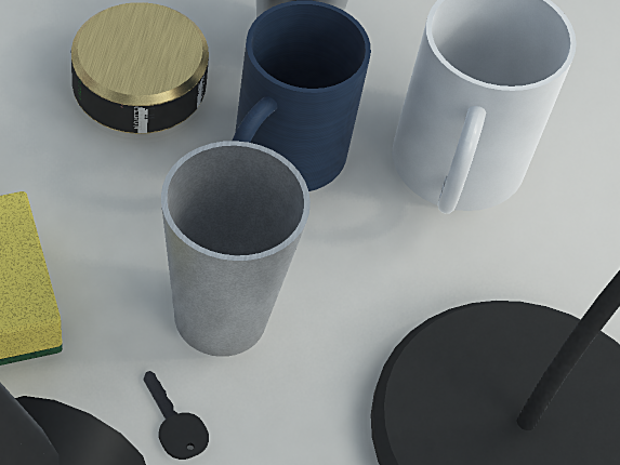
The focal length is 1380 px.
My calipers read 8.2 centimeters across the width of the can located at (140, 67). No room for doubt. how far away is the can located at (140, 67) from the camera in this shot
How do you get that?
Real size = 8.2 cm (given)
Edge pixels: (71, 68), (207, 68)
Size in the image = 207 − 71 = 136 px
Distance from the camera = focal length × real size ÷ size in the image = 1380 × 8.2 ÷ 136 = 83.2 cm
